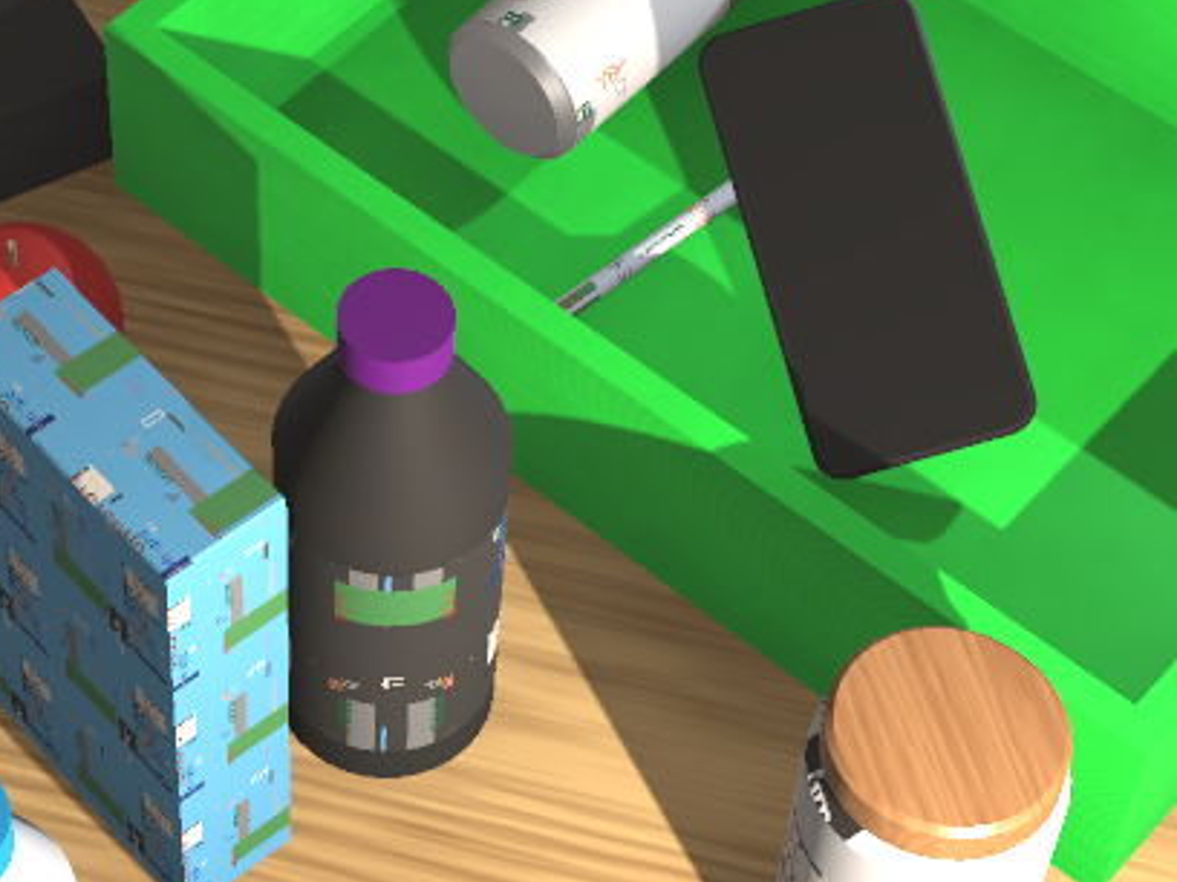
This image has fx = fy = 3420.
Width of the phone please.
~6.8 centimetres
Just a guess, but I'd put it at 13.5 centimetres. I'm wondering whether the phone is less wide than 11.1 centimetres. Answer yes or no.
Yes
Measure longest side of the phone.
~14 centimetres
